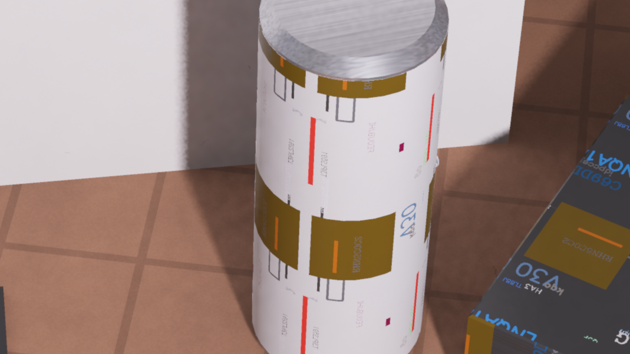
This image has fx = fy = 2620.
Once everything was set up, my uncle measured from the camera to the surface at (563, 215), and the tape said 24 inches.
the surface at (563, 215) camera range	24 inches
